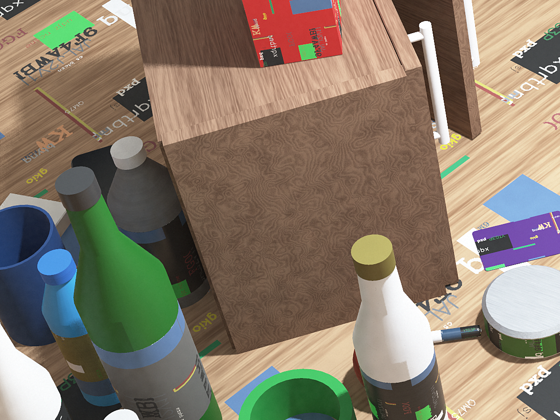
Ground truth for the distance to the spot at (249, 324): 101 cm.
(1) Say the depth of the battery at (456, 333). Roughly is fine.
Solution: The camera sees the battery at (456, 333) at a depth of 99 cm.
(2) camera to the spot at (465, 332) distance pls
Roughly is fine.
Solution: The camera depth at the spot at (465, 332) is 99 cm.
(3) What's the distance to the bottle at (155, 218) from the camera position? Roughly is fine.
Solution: Relative to the camera, the bottle at (155, 218) sits at a depth of 101 cm.
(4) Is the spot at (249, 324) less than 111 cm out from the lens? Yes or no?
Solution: yes
